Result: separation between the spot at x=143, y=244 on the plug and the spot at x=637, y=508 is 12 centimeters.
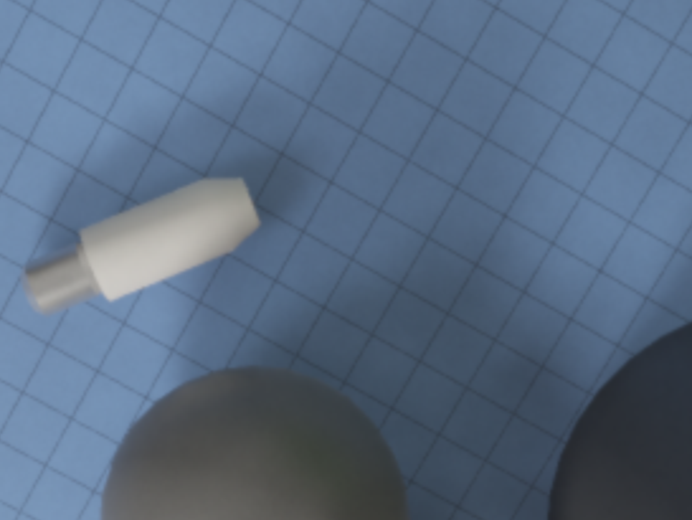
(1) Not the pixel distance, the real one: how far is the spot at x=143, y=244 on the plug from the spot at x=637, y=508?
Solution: From the spot at x=143, y=244 on the plug to the spot at x=637, y=508 it is 12 centimeters.
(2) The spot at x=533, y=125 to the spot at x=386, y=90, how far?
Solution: A string stretched from the spot at x=533, y=125 to the spot at x=386, y=90 would measure 3.5 centimeters.
